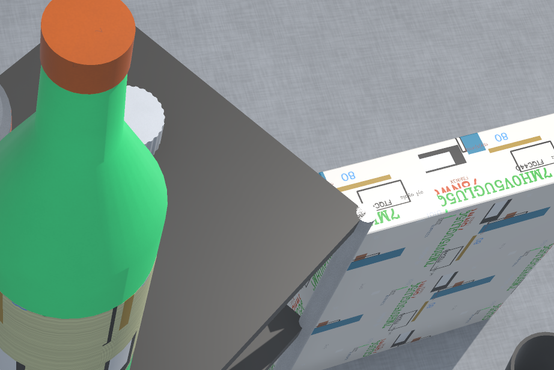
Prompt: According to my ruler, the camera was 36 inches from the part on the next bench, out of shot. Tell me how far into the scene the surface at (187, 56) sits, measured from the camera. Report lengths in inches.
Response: About 47 inches from the camera.

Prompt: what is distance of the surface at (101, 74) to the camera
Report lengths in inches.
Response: The camera is 16 inches from the surface at (101, 74).

